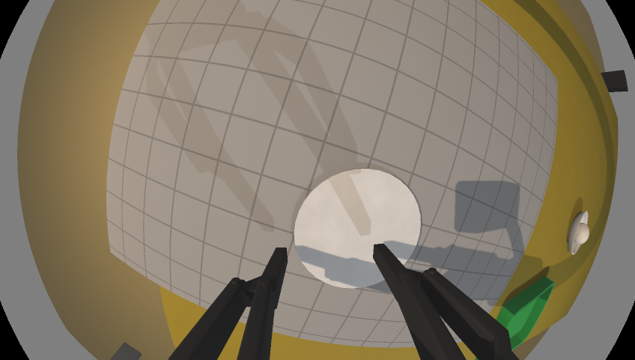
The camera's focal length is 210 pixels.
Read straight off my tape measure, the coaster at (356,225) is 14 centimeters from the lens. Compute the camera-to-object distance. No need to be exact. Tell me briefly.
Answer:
Based on your figure, 14 centimeters.
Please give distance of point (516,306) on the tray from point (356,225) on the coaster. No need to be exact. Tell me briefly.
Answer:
I get 28 centimeters.
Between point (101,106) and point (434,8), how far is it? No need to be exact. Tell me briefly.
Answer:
Straight line: 144 centimeters.
